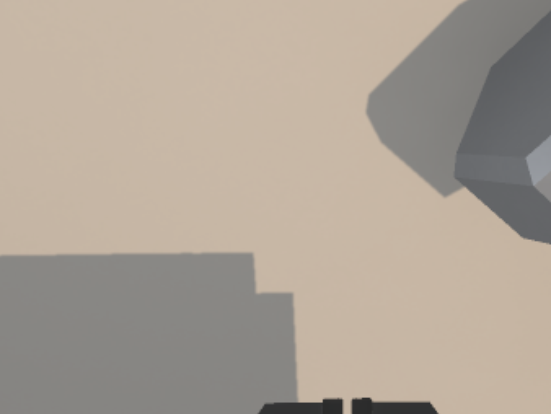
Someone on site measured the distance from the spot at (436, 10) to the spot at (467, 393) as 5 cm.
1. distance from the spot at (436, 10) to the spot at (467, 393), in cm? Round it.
You said it's 5 cm.
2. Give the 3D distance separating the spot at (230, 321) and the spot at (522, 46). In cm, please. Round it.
It comes to 5 cm.
